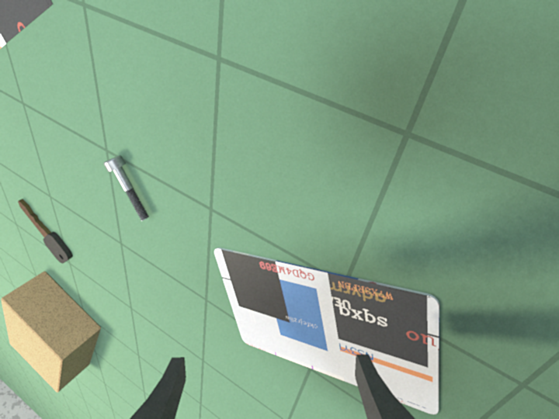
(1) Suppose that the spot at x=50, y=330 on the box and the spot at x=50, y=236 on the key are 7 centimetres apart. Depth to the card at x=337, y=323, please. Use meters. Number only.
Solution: 0.127
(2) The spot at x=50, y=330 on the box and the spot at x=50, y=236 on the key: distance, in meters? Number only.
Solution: 0.07
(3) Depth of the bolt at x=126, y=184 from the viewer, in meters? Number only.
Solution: 0.147
